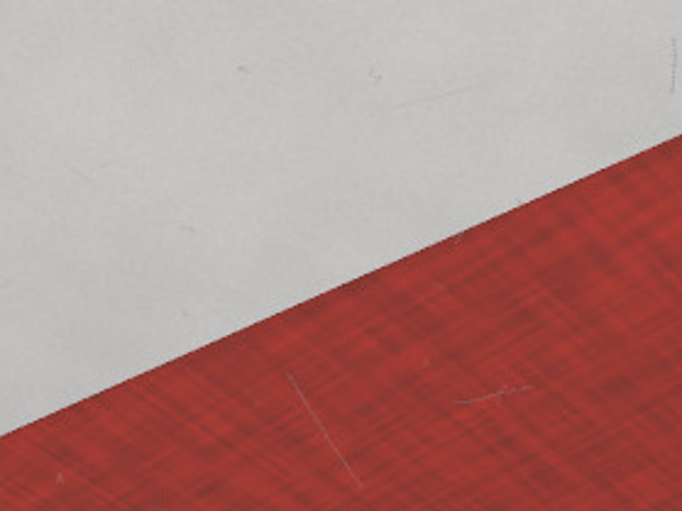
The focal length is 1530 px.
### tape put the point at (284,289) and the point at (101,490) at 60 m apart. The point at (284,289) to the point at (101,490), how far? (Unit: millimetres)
About 60mm, going by the photo. Is 60 m a typo?

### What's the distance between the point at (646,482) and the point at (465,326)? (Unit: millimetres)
Approximately 52mm.

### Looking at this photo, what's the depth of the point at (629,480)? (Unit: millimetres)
Around 270mm.

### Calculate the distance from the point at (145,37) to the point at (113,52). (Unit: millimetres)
Roughly 5mm.

